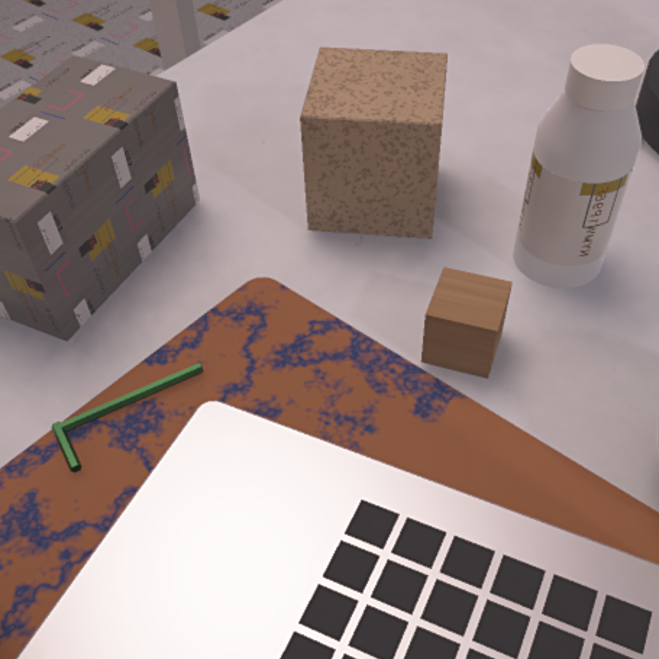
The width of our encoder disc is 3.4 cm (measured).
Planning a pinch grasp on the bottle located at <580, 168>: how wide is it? 4.5 cm
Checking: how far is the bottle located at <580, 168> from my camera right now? 33.6 cm
